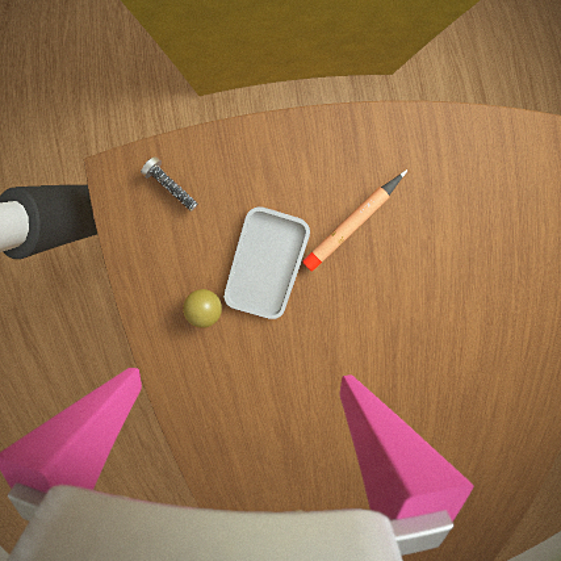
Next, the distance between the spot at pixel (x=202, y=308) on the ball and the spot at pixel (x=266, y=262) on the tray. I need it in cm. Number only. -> 8
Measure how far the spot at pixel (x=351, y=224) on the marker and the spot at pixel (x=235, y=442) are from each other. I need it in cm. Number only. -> 31.7
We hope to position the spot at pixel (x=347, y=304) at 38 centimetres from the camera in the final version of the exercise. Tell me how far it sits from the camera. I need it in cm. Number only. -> 35.3
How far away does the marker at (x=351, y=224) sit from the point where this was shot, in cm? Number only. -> 31.5
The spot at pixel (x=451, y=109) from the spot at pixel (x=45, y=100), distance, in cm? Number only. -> 159.3
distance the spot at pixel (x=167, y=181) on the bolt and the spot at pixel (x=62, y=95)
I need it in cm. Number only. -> 135.2
